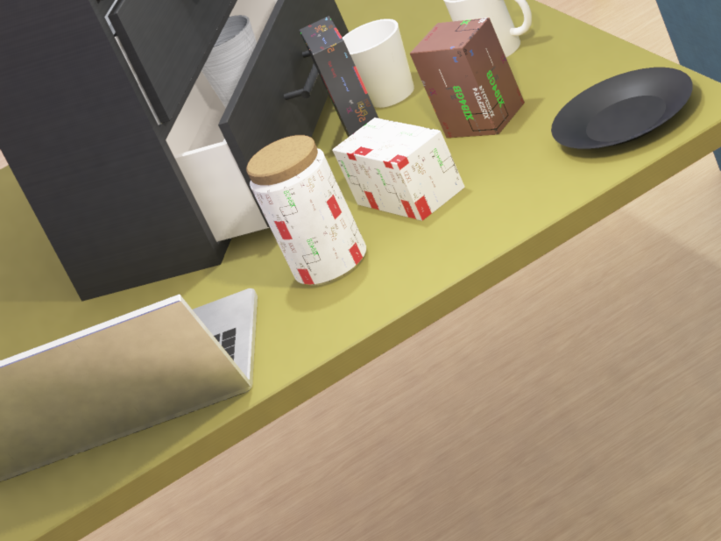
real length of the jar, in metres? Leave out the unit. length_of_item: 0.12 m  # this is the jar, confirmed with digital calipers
0.12
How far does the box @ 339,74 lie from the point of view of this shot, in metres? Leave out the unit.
1.86
